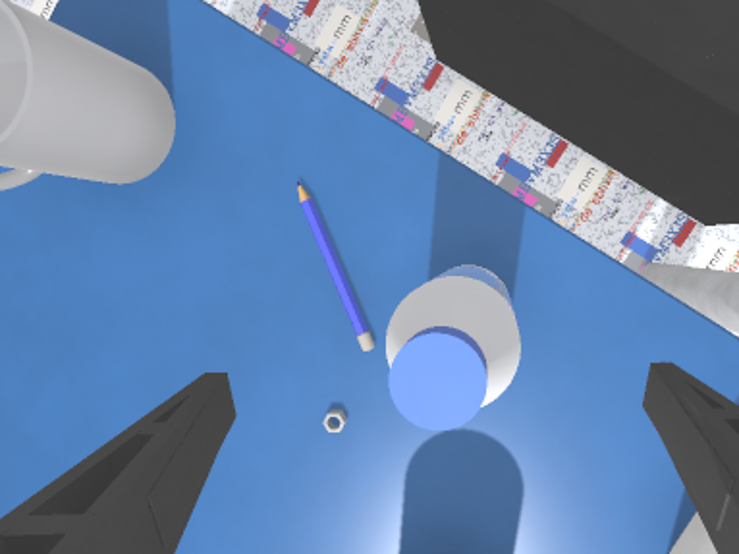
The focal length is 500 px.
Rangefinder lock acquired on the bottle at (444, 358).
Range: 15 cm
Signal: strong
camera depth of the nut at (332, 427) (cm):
35
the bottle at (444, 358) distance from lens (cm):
15
